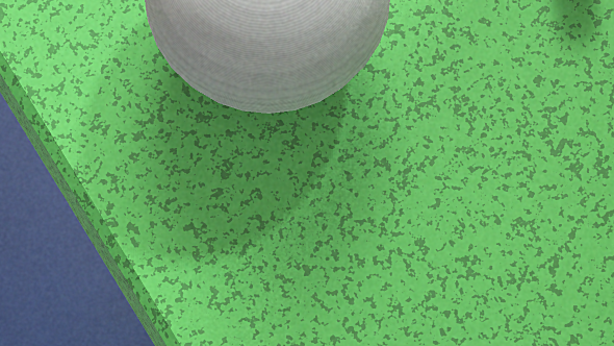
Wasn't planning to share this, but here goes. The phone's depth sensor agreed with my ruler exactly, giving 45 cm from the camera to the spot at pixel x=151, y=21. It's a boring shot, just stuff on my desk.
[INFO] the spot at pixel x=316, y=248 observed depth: 46 cm.
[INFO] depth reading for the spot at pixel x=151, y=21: 45 cm.
